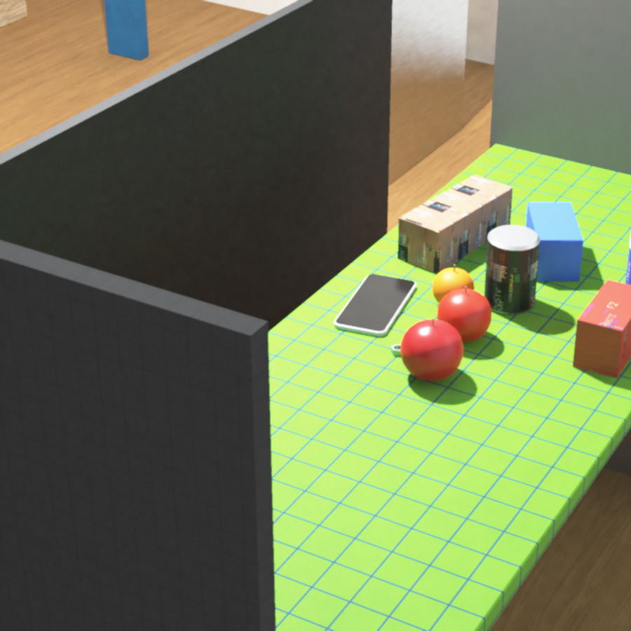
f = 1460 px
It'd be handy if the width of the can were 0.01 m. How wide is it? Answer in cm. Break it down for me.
Depth ≈ 204.4 cm
Endpoints: (486, 268), (537, 271)
Size in pixels = √((537 - 486)² + (271 - 268)²) = 51 px
True size = depth · size in pixels / focal length = 204.4 · 51 / 1460 = 7.1 cm
